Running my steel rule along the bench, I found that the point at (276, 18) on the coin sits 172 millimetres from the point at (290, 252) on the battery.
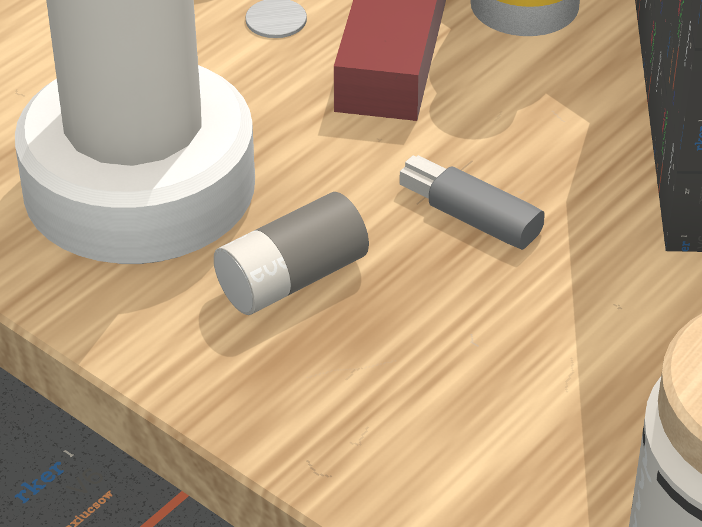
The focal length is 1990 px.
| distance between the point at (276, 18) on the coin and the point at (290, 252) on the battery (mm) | 172 |
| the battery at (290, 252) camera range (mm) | 717 |
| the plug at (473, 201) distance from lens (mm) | 753 |
